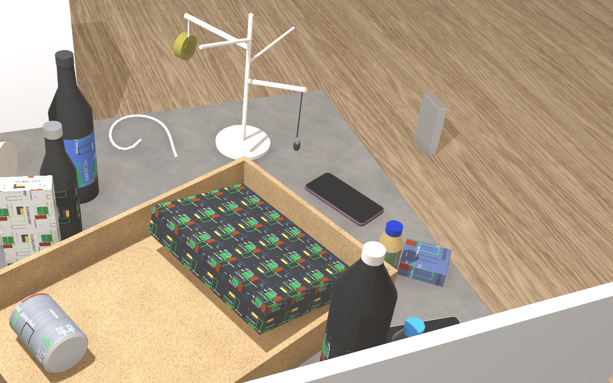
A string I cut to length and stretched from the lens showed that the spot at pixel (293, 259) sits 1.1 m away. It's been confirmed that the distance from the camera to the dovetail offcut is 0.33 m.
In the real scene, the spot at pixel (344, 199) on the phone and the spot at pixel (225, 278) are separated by 0.334 m, point to point.
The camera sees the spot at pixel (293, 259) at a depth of 1.1 m.
